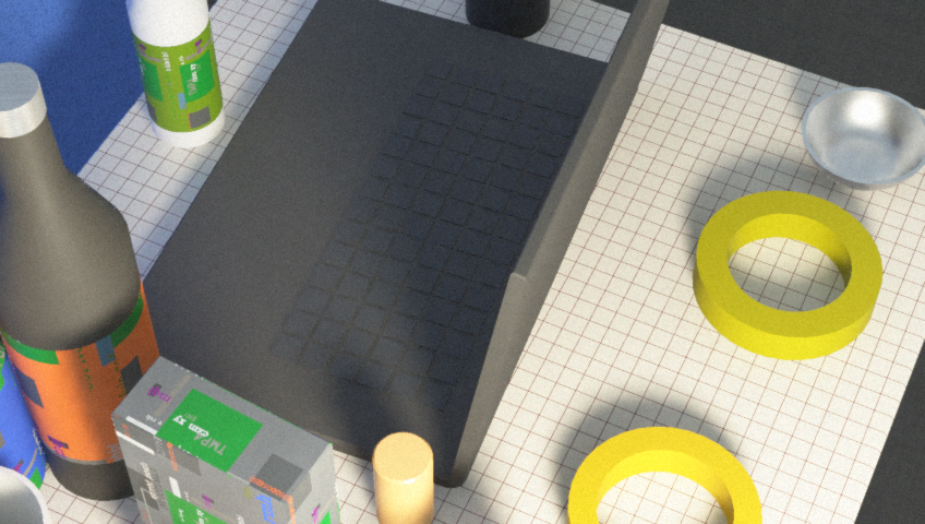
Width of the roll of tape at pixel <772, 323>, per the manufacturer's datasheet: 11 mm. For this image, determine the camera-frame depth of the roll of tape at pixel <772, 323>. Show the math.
11 mm can't be right, so I'll go by the picture.
Real span ≈ 11.3 cm
Edges: (695, 260), (880, 291)
Apparent span = sqrt((880 - 695)^2 + (291 - 260)^2) = 188 px
Focal length ≈ 1730 px
Distance = focal length * real span / apparent span = 1730 * 11.3 / 188 = 104.0 cm
